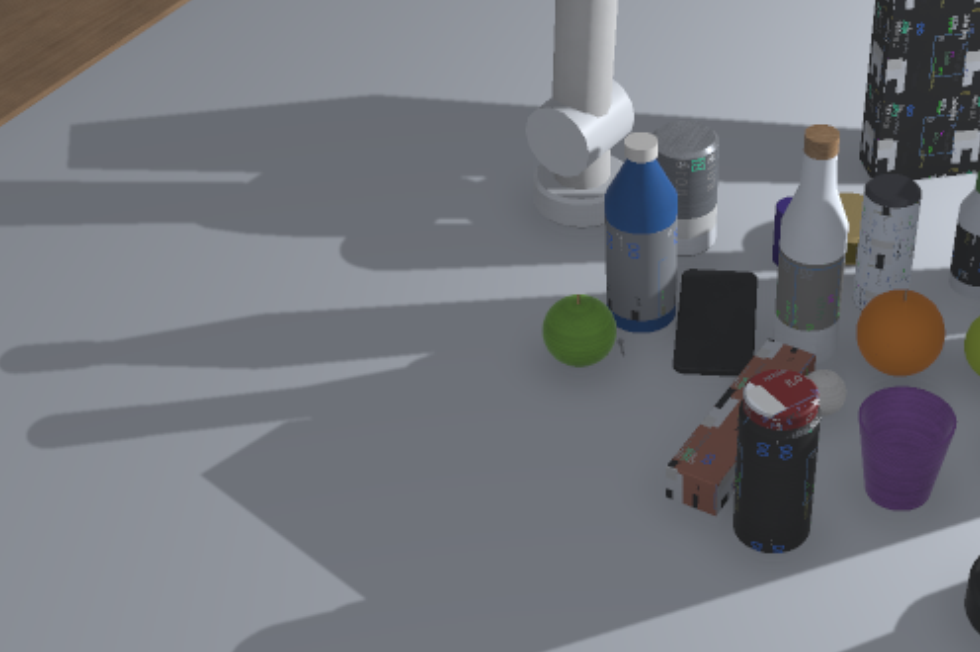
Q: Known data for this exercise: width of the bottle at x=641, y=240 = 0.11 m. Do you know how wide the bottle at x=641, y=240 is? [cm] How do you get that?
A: Real size = 11.0 cm (given)
There's nothing to calculate: the width is 11.0 cm.
